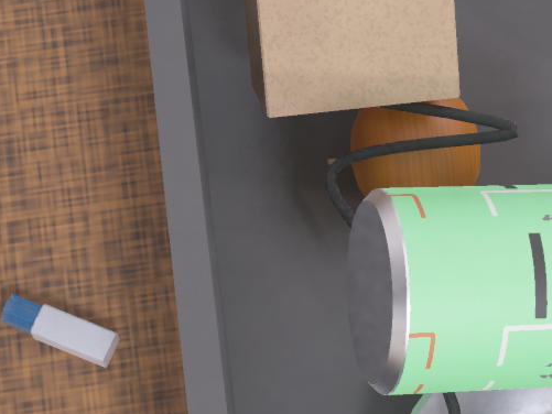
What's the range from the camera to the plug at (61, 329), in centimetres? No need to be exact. 78 cm
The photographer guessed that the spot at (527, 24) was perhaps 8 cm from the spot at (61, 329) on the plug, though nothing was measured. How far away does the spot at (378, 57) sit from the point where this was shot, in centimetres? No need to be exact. 73 cm
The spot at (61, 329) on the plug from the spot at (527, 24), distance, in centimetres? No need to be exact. 25 cm
